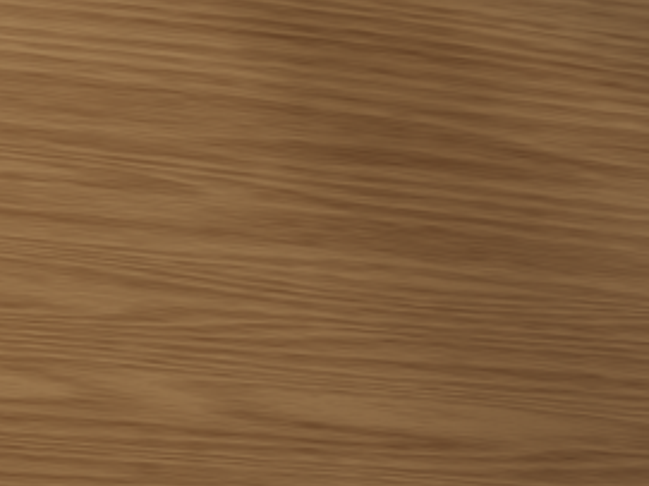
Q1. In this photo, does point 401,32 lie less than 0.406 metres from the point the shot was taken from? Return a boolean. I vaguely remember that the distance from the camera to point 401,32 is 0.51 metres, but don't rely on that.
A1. true

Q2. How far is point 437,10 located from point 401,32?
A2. 0.012 metres

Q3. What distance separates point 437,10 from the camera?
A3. 0.292 metres

